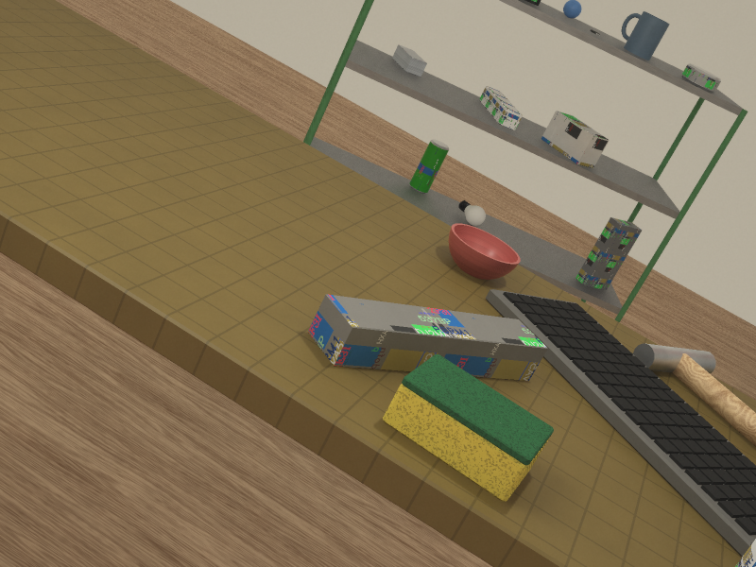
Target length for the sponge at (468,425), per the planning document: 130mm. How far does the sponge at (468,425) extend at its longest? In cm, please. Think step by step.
Distance ≈ 69.2 cm
Edges: (402, 380), (531, 467)
Apparent size = sqrt((531 - 402)^2 + (467 - 380)^2) = 156 px
Focal length ≈ 1020 px
Real size = distance * apparent size / focal length = 69.2 * 156 / 1020 = 10.6 cm
